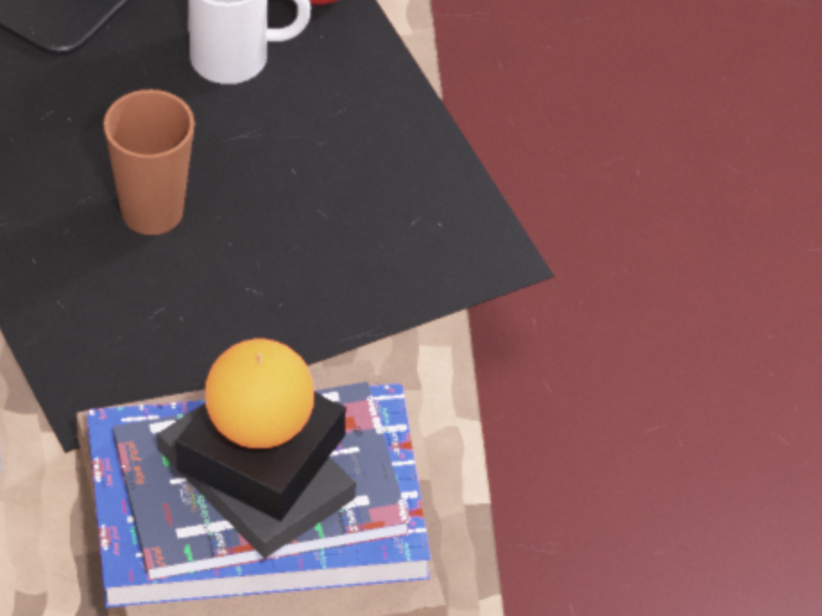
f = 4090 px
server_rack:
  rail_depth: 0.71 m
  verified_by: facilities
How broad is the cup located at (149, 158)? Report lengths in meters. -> 0.06 m
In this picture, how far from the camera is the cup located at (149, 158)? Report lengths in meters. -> 3.27 m
